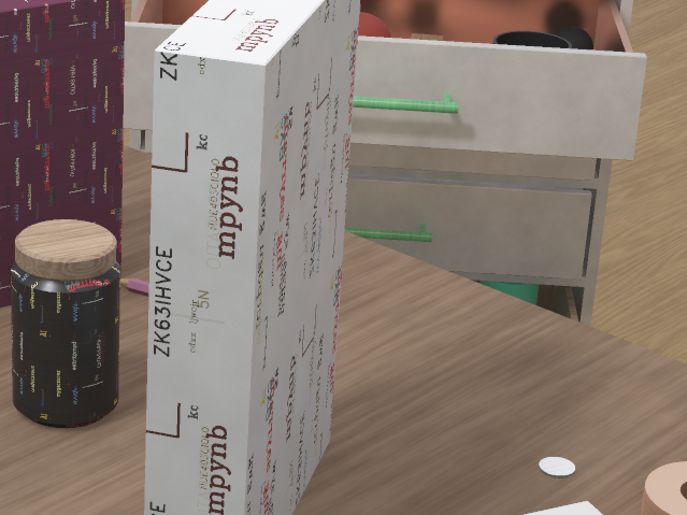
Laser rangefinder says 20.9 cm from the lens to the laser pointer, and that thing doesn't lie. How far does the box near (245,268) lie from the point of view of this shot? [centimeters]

90.3

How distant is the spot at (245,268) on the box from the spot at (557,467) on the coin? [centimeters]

31.7

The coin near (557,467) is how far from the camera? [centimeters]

114.1

